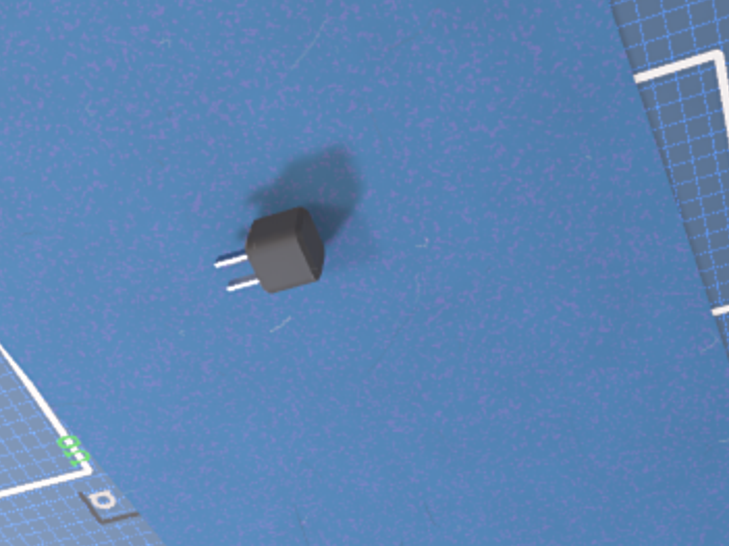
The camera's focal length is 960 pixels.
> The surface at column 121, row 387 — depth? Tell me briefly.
It's about 475 millimeters away.
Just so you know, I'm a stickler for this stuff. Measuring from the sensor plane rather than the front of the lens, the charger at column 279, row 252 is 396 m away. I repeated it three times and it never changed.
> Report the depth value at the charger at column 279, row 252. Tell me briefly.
396 m can't be right. It looks like about 396 millimeters.
